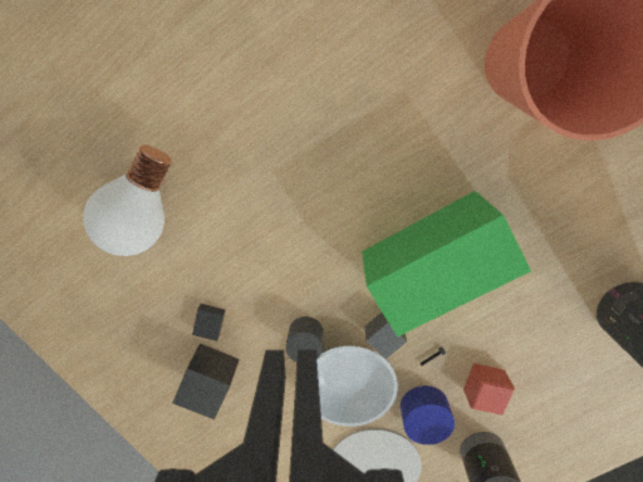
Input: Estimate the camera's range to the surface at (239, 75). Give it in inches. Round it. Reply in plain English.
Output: The scene depth at the surface at (239, 75) is 14 inches.
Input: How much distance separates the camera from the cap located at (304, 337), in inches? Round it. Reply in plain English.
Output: Seen from the camera, the cap located at (304, 337) lies at a depth of 16 inches.
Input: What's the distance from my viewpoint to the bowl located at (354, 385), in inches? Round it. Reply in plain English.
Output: Seen from the camera, the bowl located at (354, 385) lies at a depth of 18 inches.
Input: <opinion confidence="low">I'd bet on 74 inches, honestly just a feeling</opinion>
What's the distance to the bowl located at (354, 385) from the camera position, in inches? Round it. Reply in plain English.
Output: The depth of the bowl located at (354, 385) is 18 inches.
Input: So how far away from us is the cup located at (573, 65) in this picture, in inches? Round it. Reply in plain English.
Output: The cup located at (573, 65) has a depth from the camera of 13 inches.
